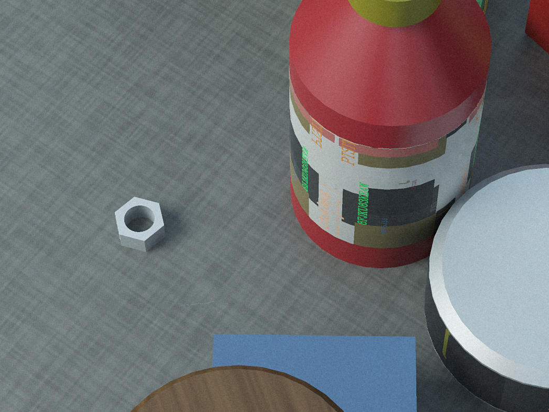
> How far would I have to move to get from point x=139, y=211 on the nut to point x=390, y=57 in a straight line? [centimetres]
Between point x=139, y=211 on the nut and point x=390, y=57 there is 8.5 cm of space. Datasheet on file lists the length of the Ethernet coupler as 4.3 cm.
8.5 cm
